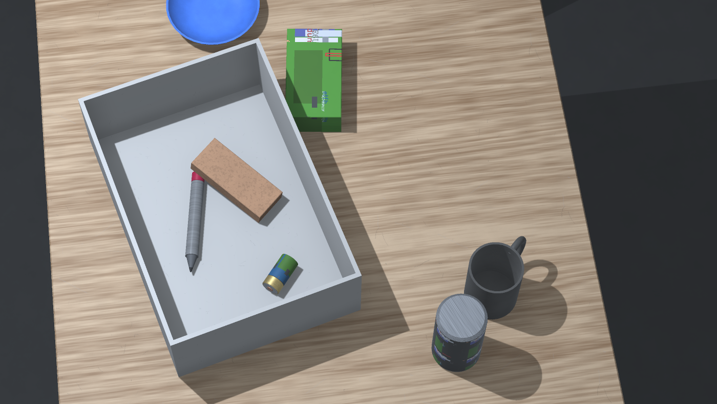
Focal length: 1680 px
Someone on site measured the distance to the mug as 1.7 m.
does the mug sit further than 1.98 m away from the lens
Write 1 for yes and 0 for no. 0
